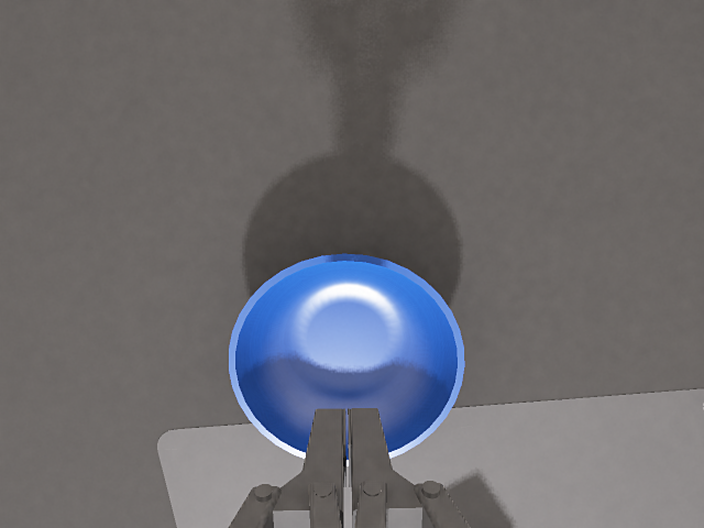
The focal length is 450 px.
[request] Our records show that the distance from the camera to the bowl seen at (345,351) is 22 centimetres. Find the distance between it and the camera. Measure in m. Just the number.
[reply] 0.22
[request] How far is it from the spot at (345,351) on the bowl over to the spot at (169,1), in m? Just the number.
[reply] 0.168
